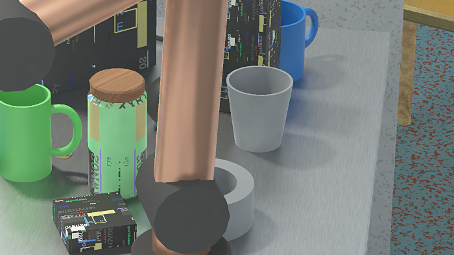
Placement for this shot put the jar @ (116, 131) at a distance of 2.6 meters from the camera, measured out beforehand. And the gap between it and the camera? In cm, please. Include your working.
Distance from the camera = 260.0 cm (given)
There's nothing to calculate: the depth is 260.0 cm.
